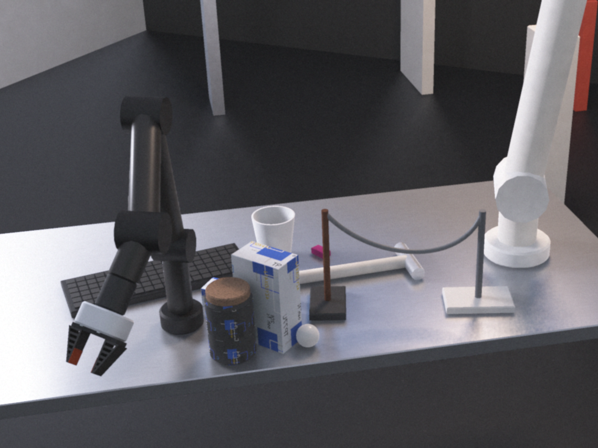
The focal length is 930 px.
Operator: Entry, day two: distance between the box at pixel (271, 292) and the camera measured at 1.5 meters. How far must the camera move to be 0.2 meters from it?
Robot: That comes to 1.3 meters.
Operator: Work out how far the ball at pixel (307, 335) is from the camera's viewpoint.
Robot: 1.54 meters.
